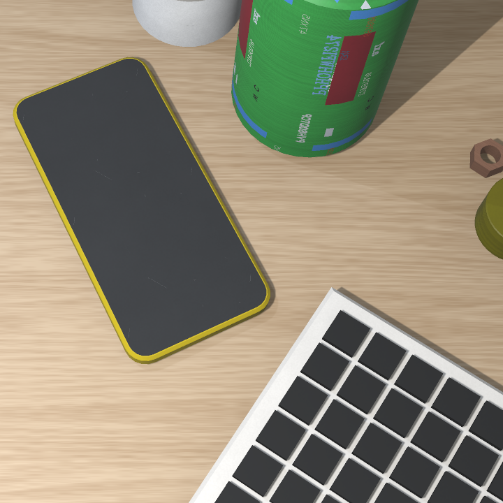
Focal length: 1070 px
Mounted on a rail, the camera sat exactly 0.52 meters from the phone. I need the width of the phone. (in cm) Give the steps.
Distance from the camera ≈ 52.0 cm (from the question)
Edges: (71, 240), (207, 174)
Apparent size = √((207 − 71)² + (240 − 174)²) = 151 px
True size = distance from the camera × apparent size / focal length = 52.0 × 151 / 1070 = 7.3 cm
